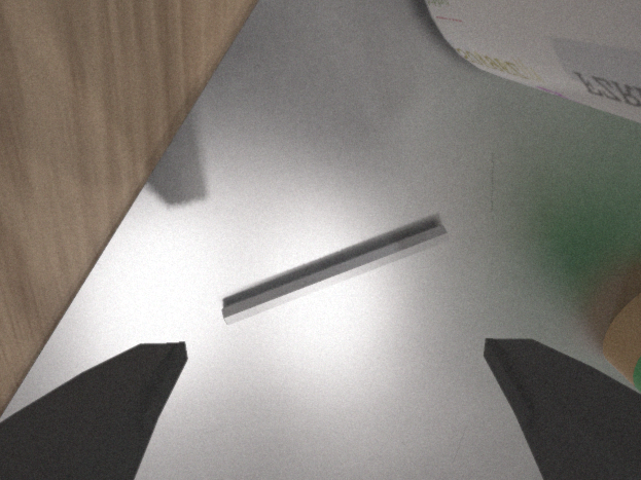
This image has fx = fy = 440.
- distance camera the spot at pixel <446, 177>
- That's 11.8 centimetres.
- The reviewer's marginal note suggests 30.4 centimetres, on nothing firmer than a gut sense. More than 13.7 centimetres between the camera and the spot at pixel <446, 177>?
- no
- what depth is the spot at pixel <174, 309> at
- Its depth is about 12 centimetres.
